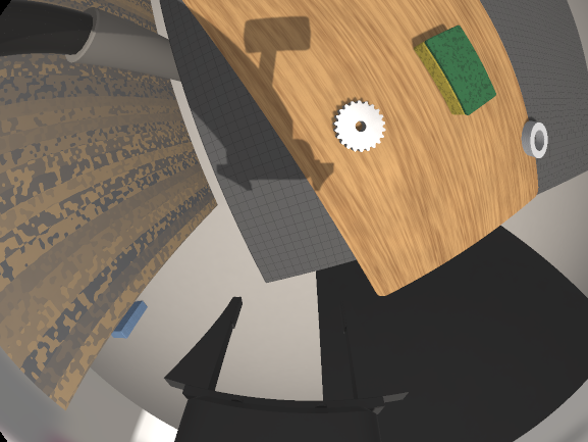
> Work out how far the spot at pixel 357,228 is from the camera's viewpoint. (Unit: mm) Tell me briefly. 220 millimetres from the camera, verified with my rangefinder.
It's 220 millimetres away.
